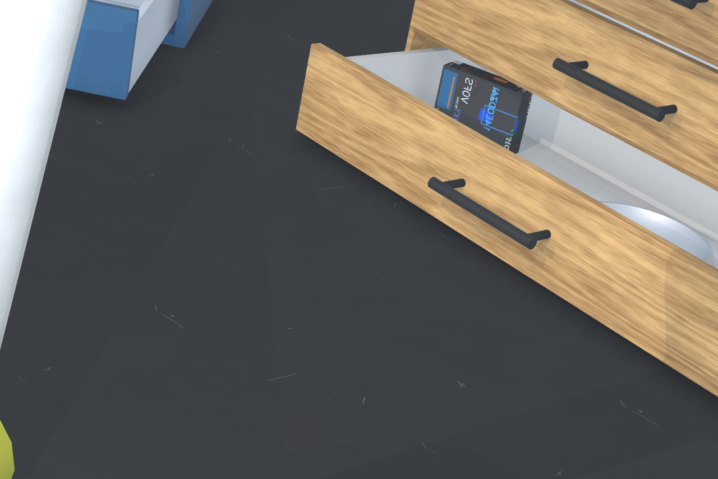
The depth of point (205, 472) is 110 cm.
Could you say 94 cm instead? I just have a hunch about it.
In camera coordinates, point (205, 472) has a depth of 110 cm.
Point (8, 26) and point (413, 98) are 89 cm apart.
